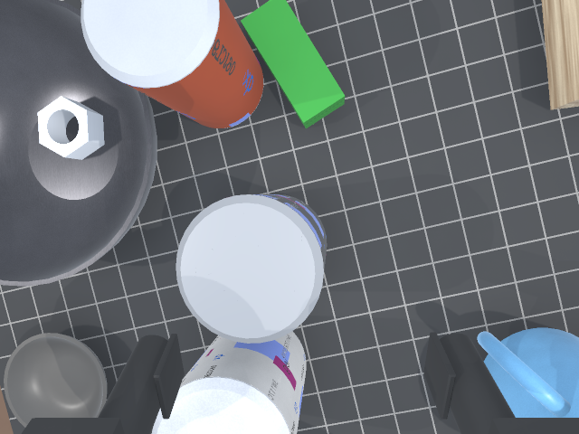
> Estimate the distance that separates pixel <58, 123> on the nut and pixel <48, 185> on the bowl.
~5.1 centimetres.
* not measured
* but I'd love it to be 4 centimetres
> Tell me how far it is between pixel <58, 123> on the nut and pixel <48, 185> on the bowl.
~5.1 centimetres.
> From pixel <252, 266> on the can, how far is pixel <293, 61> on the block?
~15.1 centimetres.
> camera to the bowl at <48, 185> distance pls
~31.1 centimetres.
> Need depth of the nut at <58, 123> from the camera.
~29.7 centimetres.
